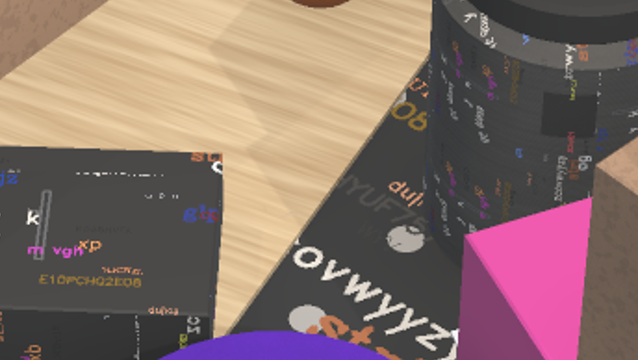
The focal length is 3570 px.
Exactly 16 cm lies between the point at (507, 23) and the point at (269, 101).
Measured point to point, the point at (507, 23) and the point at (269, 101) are 16 cm apart.
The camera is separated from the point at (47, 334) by 112 cm.
